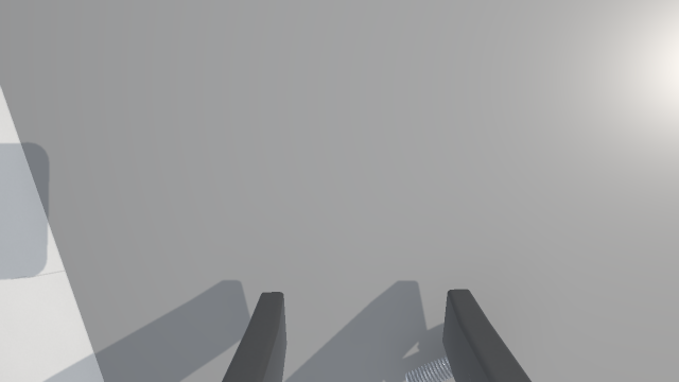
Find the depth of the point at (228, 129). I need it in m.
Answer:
0.177m
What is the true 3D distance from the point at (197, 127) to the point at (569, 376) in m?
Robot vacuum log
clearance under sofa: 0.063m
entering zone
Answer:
0.161m
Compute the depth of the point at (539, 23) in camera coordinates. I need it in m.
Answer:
0.161m
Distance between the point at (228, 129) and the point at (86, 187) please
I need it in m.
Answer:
0.061m
